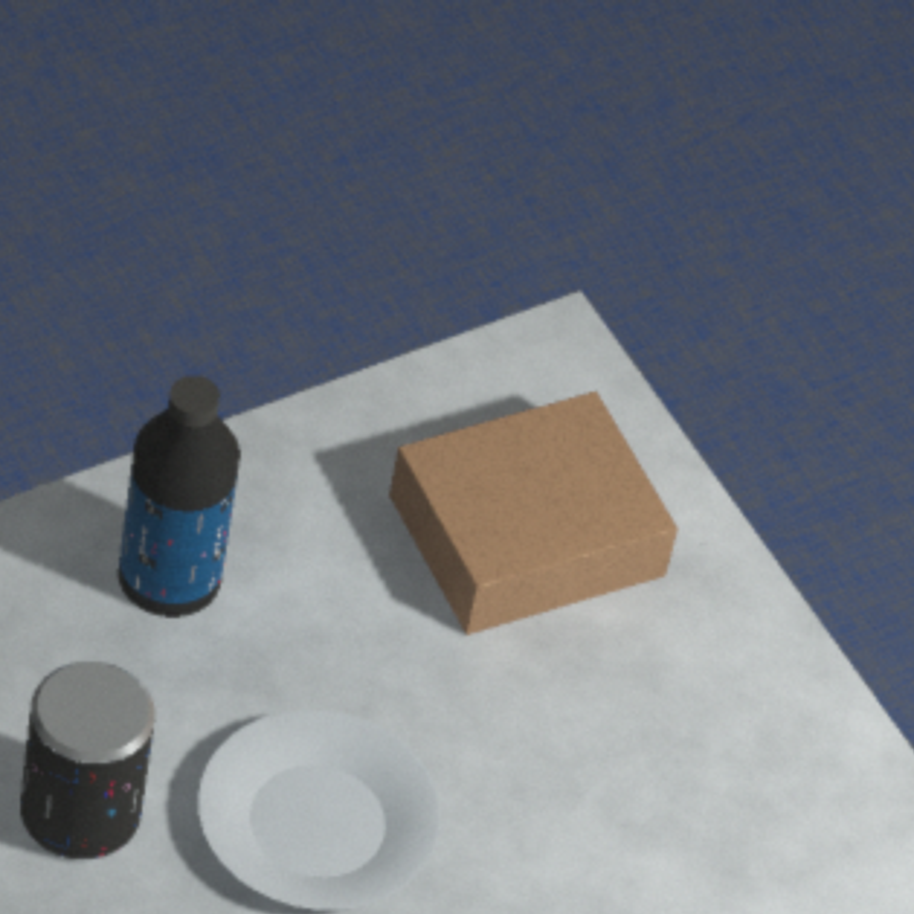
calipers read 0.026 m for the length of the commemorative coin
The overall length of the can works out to 0.12 m.
